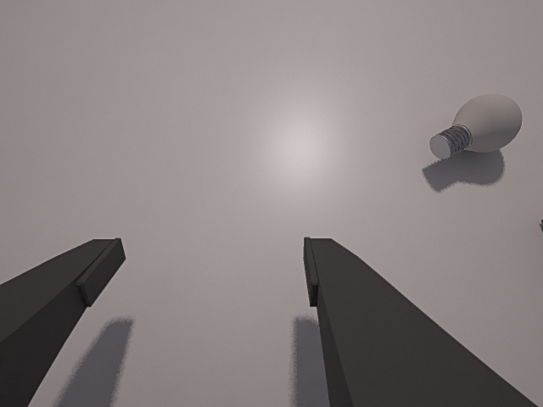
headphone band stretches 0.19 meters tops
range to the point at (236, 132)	0.16 meters
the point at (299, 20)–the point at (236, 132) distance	0.09 meters
